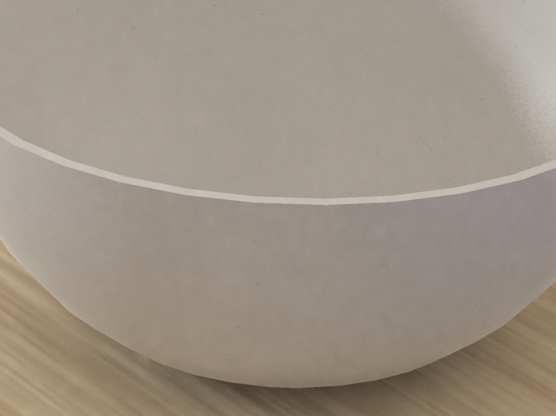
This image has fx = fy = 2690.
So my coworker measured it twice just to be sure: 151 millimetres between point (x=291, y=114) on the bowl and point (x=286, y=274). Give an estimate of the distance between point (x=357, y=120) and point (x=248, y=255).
153 millimetres
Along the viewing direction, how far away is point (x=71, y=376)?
The camera is 644 millimetres from point (x=71, y=376).
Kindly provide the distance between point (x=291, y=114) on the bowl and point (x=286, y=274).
I'll go with the given 151 millimetres.
